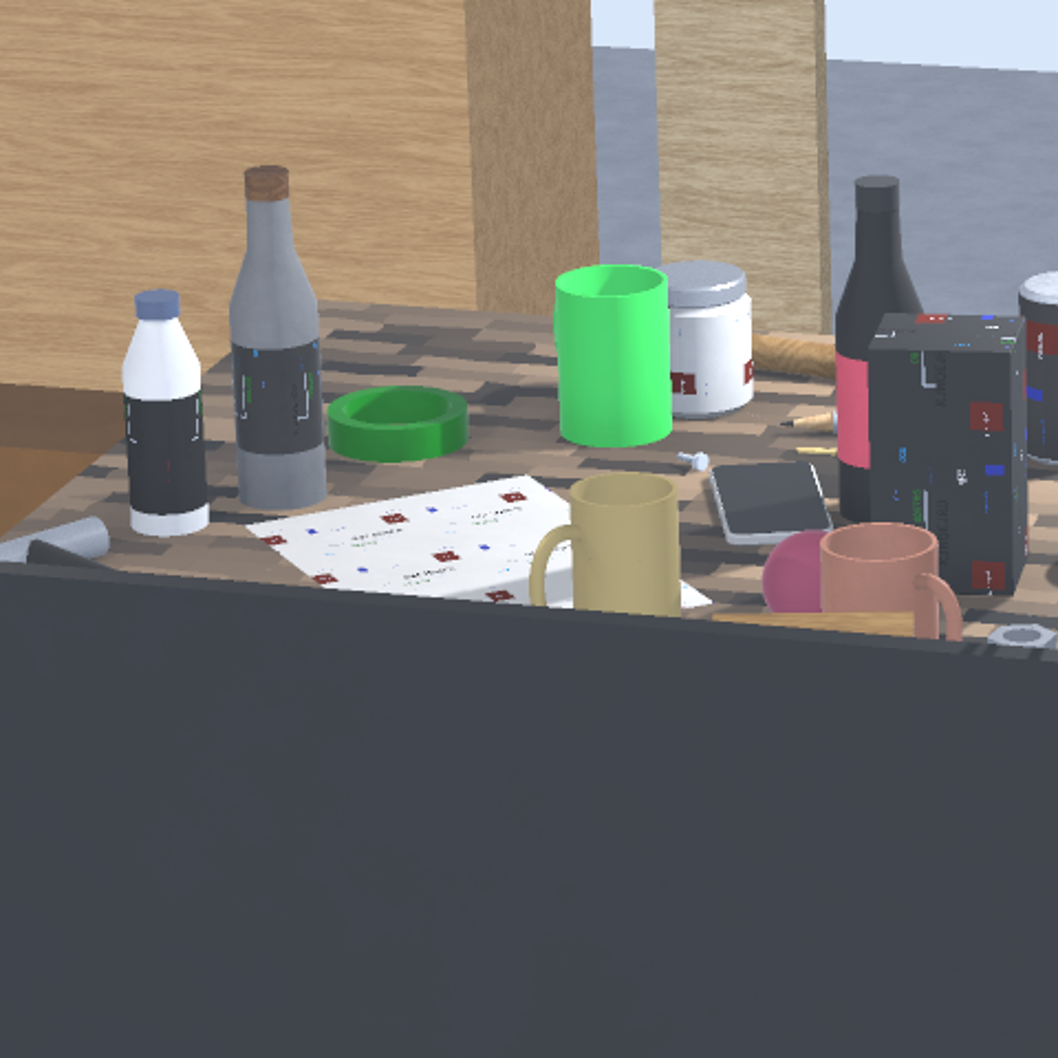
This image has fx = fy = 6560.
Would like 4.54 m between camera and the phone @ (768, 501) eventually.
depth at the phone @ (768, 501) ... 4.42 m.
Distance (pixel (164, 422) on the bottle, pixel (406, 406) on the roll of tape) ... 0.28 m.
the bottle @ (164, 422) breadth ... 0.05 m.
